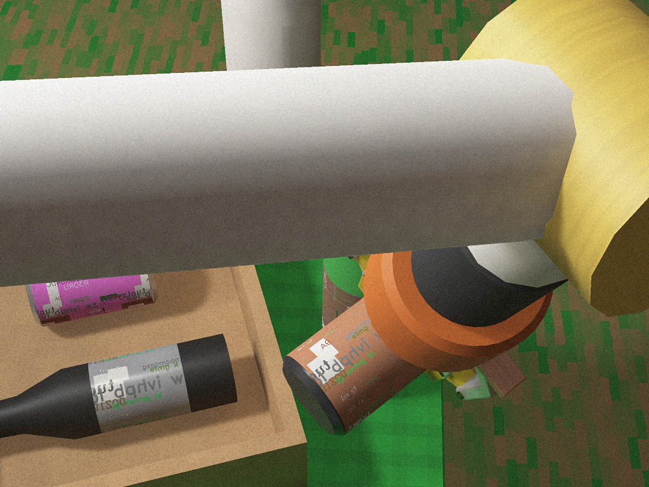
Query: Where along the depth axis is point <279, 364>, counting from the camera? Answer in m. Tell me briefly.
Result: The range from the camera to point <279, 364> is 0.813 m.
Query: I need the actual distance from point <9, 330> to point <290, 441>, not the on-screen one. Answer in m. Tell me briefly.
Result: A string stretched from point <9, 330> to point <290, 441> would measure 0.313 m.
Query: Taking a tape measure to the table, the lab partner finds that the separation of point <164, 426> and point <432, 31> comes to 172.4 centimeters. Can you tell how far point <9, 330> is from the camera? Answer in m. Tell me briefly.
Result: Point <9, 330> sits 0.92 m from the camera.
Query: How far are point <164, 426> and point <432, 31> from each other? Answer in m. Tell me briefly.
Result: The straight-line distance between point <164, 426> and point <432, 31> is 1.724 m.
